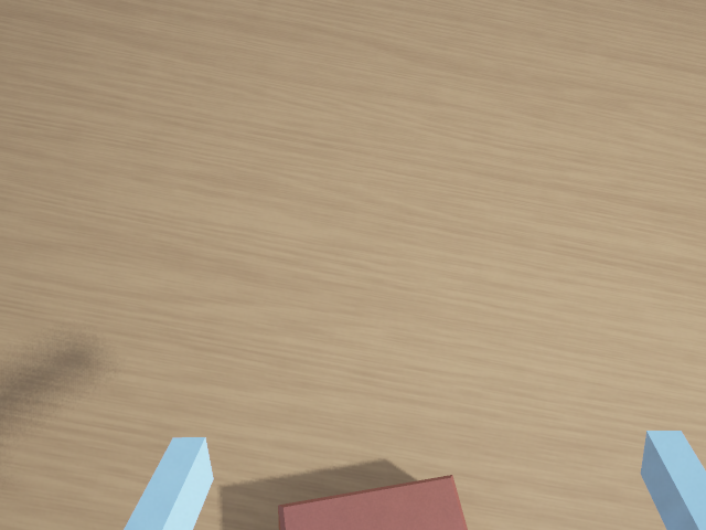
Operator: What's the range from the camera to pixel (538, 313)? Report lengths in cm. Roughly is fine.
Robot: 30 centimetres
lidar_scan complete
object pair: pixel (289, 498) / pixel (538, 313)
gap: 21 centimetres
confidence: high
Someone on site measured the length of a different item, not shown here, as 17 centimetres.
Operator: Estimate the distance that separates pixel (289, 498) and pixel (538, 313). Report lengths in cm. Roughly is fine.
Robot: 21 centimetres
